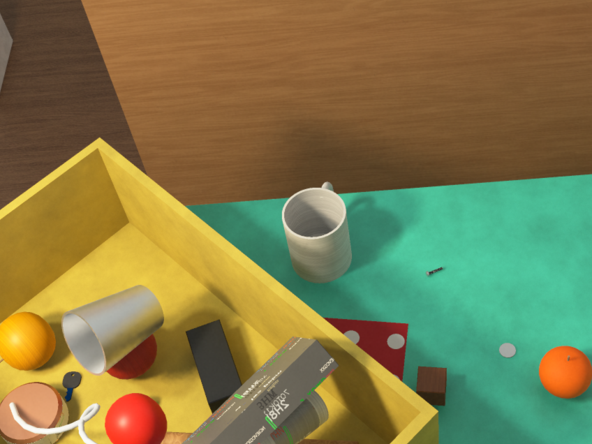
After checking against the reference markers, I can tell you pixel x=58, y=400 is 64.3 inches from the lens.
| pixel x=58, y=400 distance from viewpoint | 64.3 inches. |
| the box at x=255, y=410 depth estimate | 52.5 inches. |
